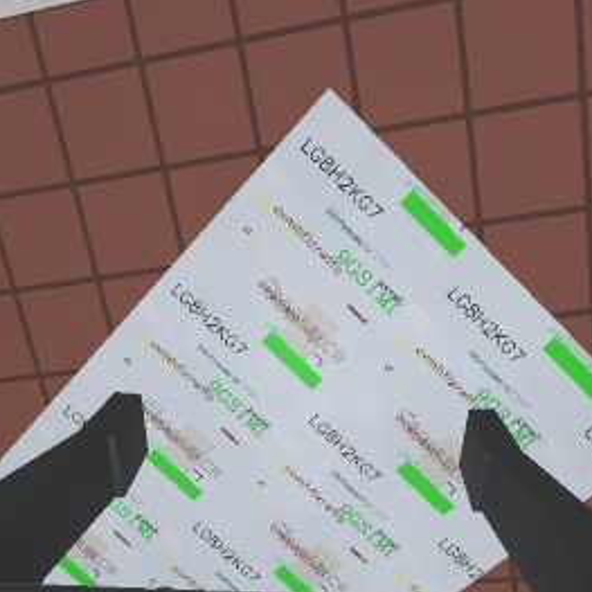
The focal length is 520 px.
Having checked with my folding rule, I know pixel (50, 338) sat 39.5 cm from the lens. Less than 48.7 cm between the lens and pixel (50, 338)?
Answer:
yes
